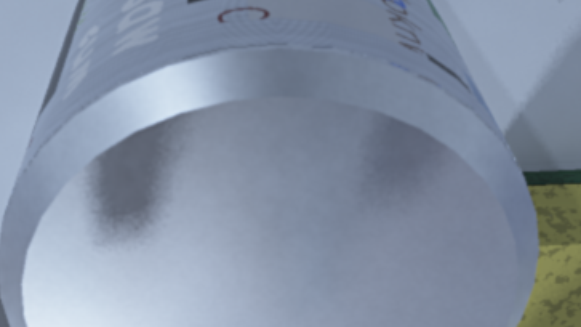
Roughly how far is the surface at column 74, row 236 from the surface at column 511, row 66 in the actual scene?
148 millimetres.
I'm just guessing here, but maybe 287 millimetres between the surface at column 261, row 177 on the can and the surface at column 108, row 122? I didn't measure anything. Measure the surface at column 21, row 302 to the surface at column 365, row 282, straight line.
45 millimetres.
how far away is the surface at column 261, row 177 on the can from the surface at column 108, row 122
19 millimetres.
